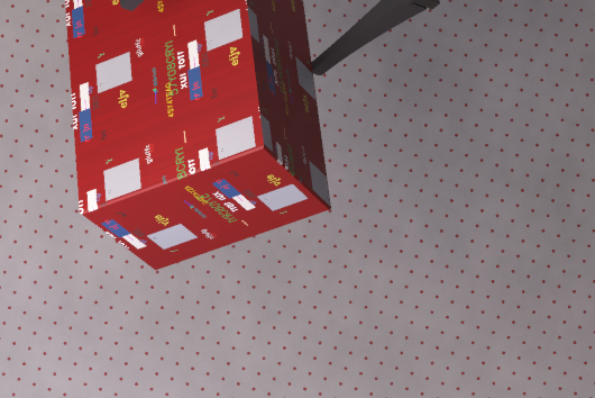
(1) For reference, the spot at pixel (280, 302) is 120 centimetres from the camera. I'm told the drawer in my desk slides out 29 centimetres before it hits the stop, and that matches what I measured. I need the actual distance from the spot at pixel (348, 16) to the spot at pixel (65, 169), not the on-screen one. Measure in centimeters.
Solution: 19 centimetres
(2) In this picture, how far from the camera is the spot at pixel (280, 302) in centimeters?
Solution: 120 centimetres
